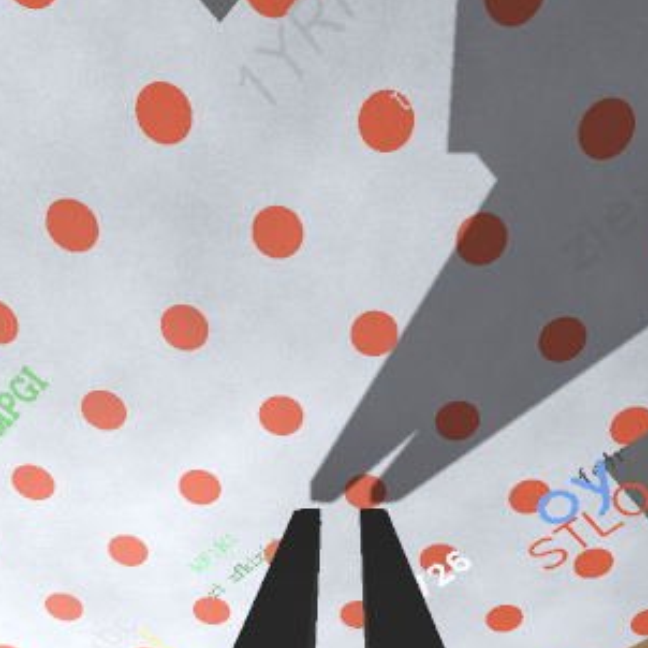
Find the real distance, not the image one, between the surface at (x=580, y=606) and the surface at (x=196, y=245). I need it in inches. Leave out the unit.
5.8
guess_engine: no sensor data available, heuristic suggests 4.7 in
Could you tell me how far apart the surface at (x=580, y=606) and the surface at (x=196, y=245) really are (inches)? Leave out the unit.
5.8
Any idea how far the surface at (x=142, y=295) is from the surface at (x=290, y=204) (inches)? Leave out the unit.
1.6
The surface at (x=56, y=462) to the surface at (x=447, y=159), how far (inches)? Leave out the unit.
4.8
